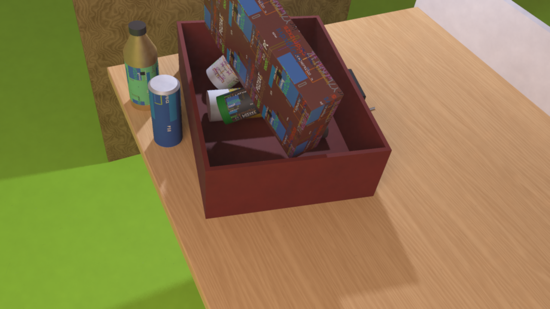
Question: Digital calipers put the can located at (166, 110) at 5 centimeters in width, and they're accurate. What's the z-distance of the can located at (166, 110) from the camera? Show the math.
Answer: Actual size ≈ 5.0 cm (your figure)
Edge pixels: (150, 112), (181, 109)
Size in pixels = √((181 − 150)² + (112 − 109)²) = 31 px
Focal length ≈ 490 px
Depth = focal length × actual size / size in pixels = 490 × 5.0 / 31 = 79.0 cm
